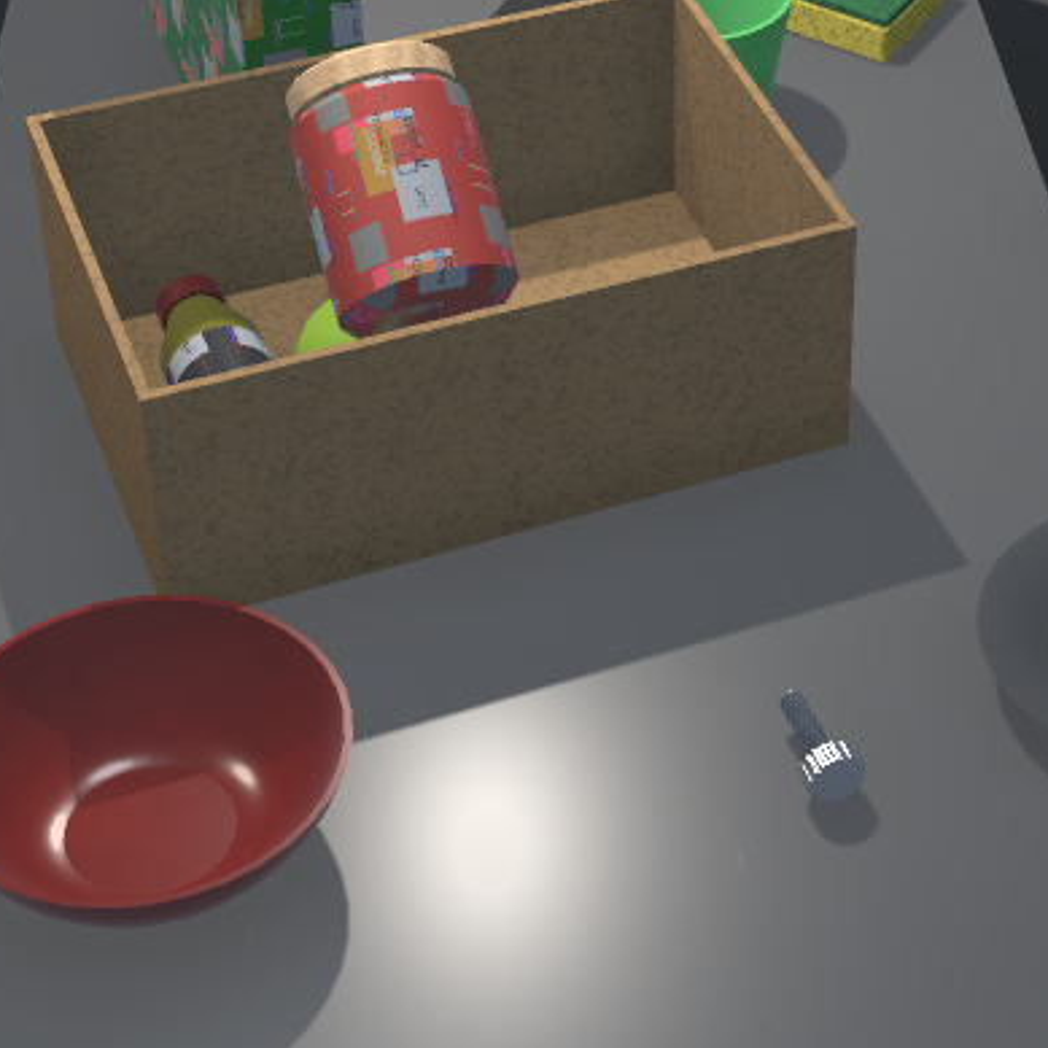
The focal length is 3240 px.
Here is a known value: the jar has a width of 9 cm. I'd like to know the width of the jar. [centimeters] 9
